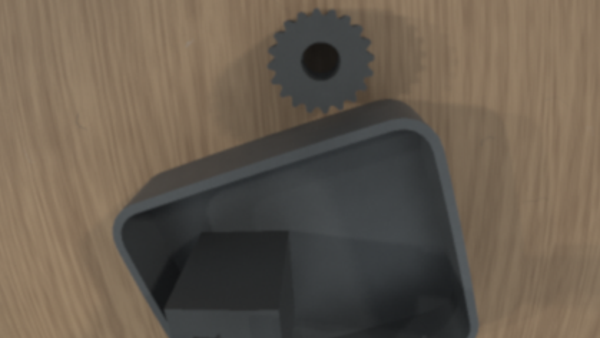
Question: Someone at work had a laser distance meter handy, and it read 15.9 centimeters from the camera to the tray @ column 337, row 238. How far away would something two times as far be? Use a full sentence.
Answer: It works out to 31.8 centimeters.

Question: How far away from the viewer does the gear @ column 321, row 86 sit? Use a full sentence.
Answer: Along the camera's viewing axis, the gear @ column 321, row 86 is 12.6 centimeters out.

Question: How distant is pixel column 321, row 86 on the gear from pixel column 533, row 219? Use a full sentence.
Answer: A string stretched from pixel column 321, row 86 on the gear to pixel column 533, row 219 would measure 9.8 centimeters.

